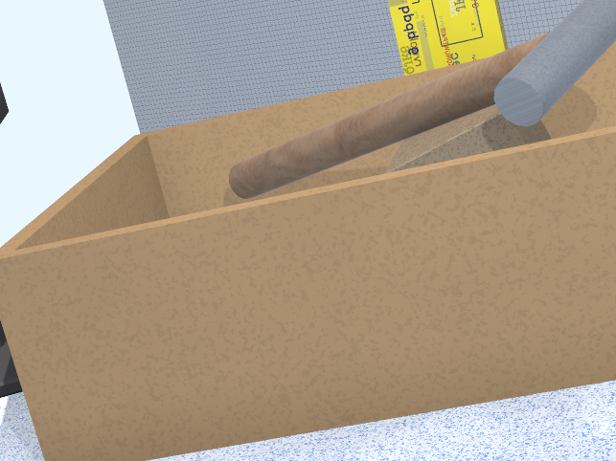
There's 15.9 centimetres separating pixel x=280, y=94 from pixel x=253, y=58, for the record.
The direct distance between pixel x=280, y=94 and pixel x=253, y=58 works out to 15.9 centimetres.
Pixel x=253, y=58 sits 488.1 centimetres from the camera.
